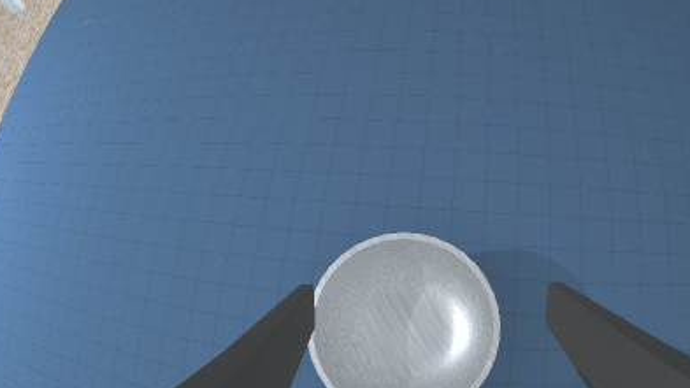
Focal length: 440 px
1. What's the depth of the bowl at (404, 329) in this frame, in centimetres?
21.2 centimeters
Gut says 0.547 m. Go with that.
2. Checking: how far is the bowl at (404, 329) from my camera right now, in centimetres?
21.2 centimeters
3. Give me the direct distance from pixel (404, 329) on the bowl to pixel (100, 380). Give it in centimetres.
20 centimeters
